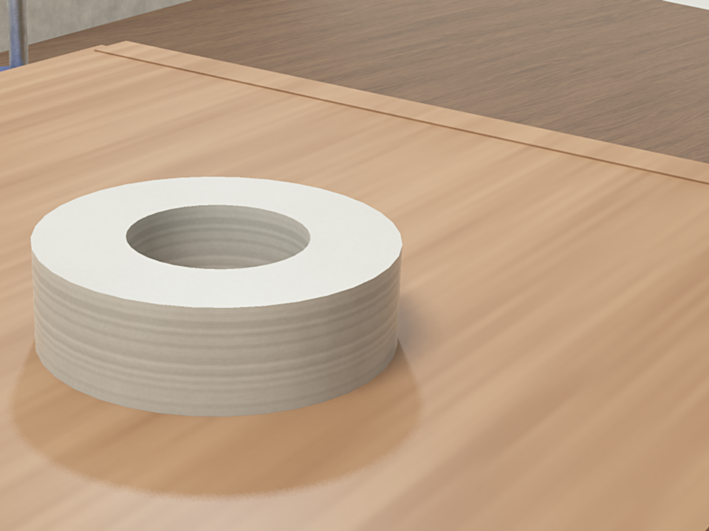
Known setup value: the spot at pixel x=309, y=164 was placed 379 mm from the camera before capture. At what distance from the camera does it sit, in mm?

379

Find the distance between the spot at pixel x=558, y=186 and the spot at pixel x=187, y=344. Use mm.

143

